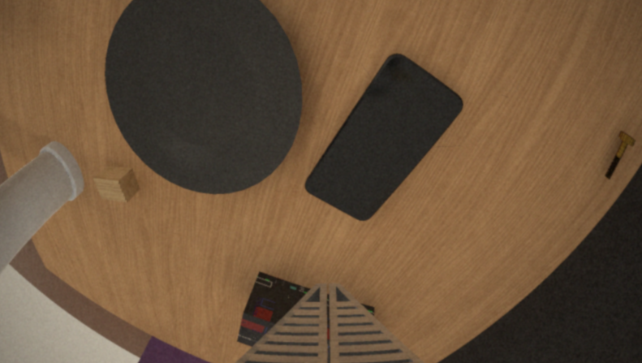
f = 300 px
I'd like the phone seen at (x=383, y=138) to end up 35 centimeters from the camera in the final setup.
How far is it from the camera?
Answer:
23.5 centimeters.
